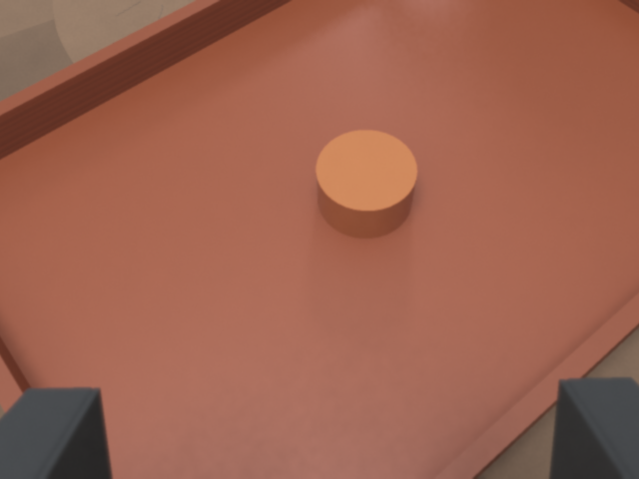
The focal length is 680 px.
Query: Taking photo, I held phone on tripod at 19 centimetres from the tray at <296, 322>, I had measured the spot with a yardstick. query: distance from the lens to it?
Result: 19 centimetres
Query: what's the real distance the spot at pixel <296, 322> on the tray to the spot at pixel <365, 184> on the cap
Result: 4 centimetres
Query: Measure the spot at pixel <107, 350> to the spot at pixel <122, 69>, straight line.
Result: 10 centimetres
